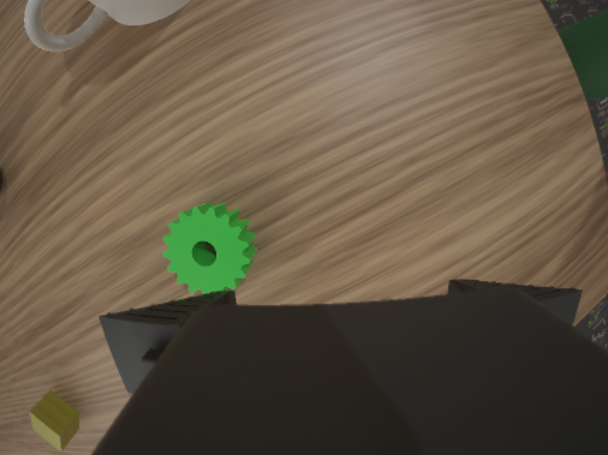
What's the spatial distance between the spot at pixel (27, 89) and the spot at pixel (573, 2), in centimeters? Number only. 215.4
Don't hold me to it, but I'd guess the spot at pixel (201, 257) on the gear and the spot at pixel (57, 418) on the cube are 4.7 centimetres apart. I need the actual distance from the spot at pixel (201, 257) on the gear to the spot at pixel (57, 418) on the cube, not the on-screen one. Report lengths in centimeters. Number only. 25.5
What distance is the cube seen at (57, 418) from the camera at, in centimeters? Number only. 17.5
